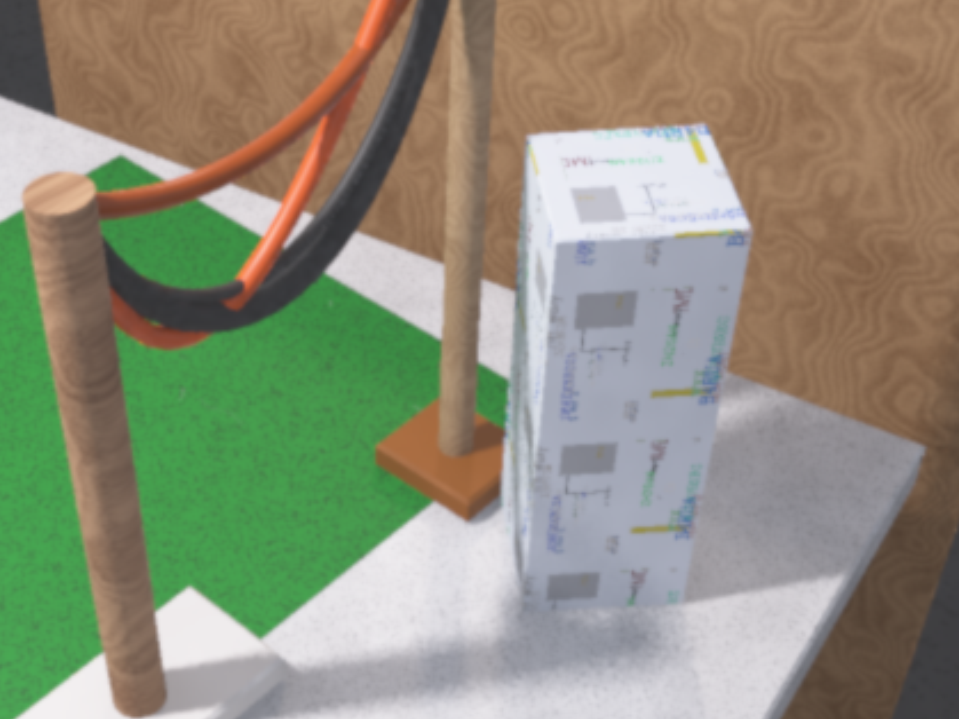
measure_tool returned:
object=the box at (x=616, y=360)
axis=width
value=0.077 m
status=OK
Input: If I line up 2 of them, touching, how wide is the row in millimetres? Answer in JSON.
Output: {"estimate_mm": 154}
